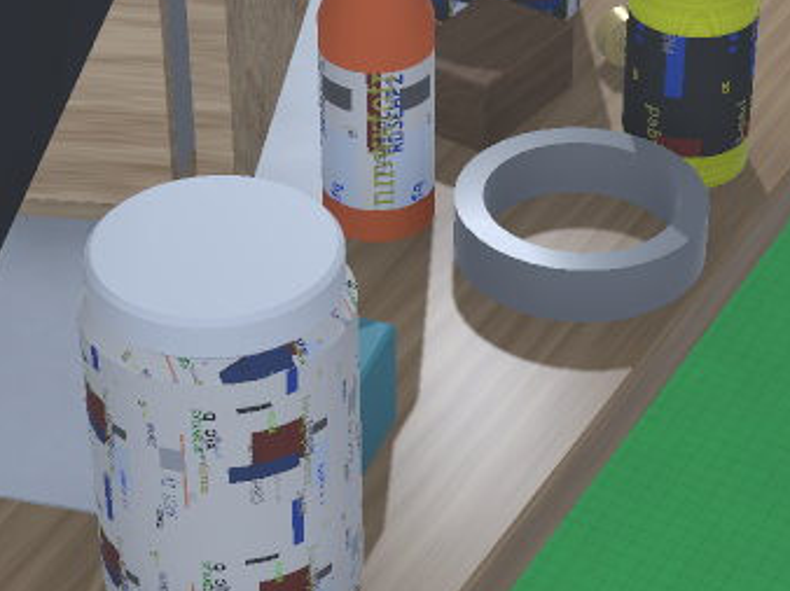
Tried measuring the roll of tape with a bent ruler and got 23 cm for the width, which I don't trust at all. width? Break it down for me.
Distance ≈ 91.6 cm
Edge pixels: (454, 225), (707, 225)
Apparent span = 707 − 454 = 253 px
Focal length ≈ 2420 px
Actual span = distance × apparent span / focal length = 91.6 × 253 / 2420 = 9.6 cm
